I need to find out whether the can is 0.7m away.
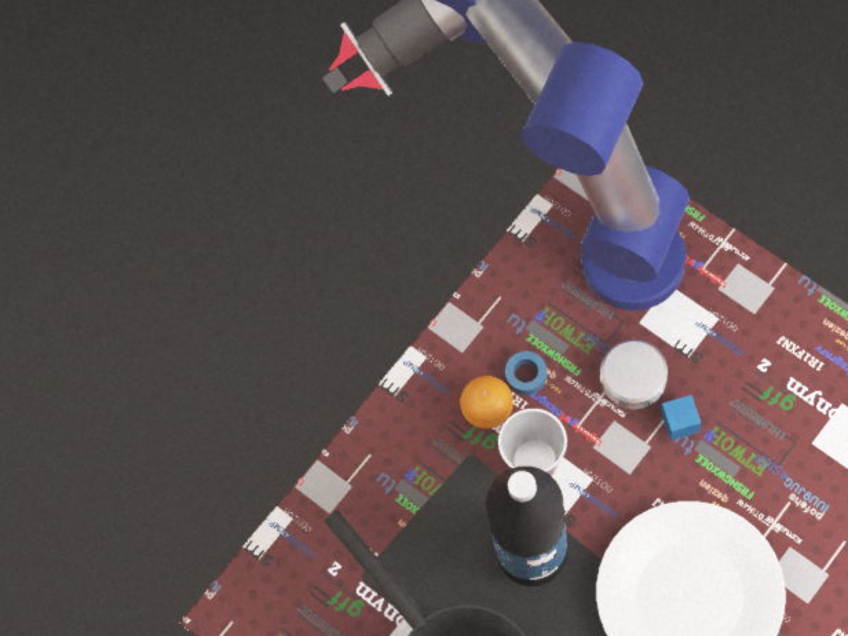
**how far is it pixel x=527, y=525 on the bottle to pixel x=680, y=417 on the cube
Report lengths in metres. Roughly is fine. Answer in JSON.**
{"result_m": 0.3}

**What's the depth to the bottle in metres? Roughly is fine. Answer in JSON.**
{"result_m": 2.1}

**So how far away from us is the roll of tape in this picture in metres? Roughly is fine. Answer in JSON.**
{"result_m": 2.4}

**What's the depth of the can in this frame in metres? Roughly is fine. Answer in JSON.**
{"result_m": 2.3}

